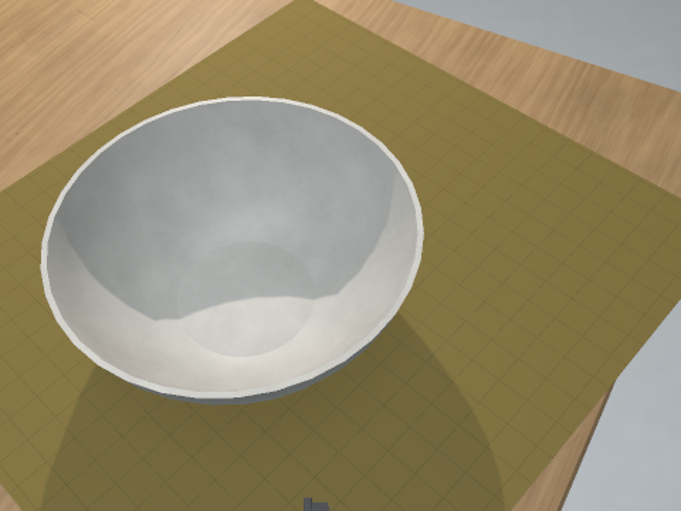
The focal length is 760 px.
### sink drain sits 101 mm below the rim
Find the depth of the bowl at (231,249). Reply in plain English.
459 mm from the camera.

